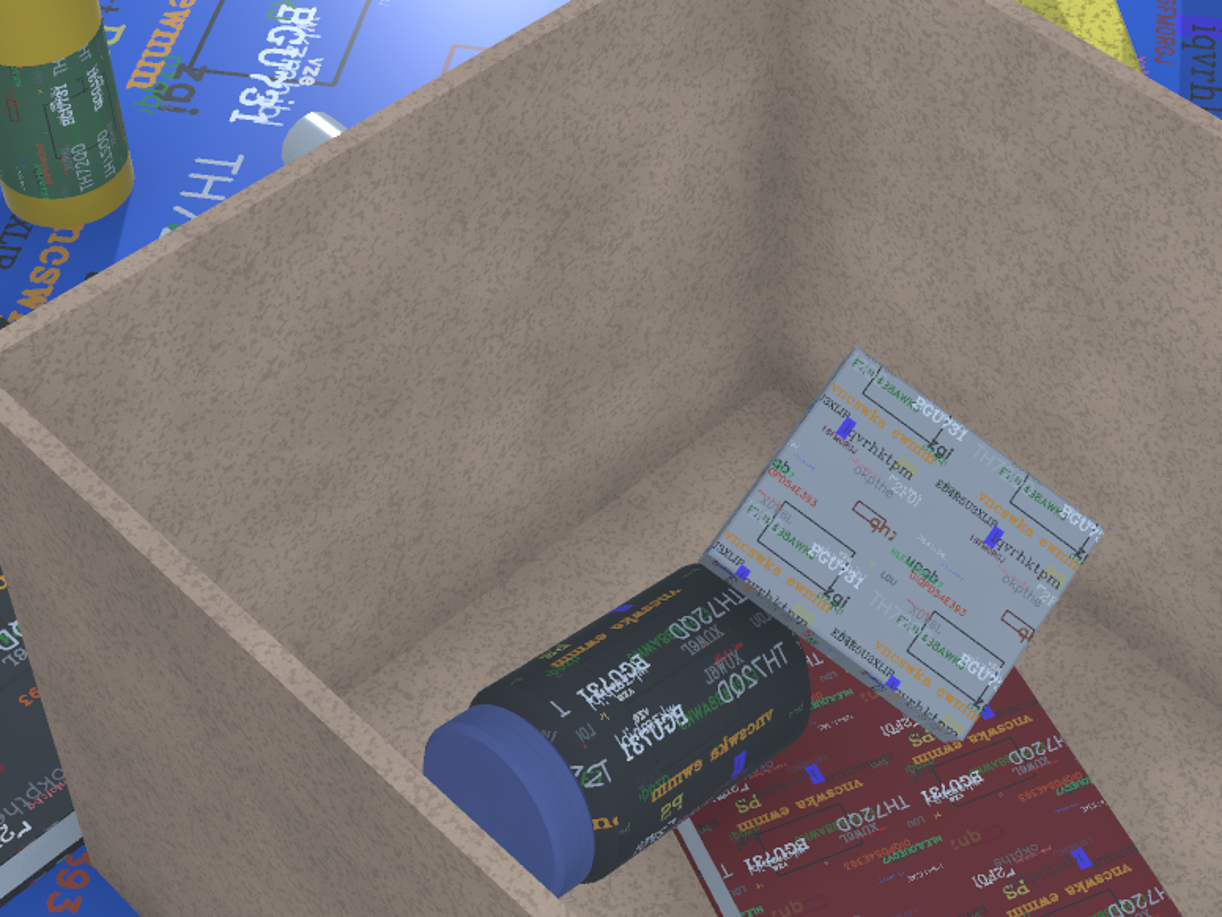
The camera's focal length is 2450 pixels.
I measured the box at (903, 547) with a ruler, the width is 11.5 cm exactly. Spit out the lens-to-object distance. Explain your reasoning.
Physical size = 11.5 cm, as given
Edges: (776, 452), (1031, 640)
Size in the image = √((1031 - 776)² + (640 - 452)²) = 317 px
Distance from the camera = focal length · physical size / size in the image = 2450 · 11.5 / 317 = 88.9 cm
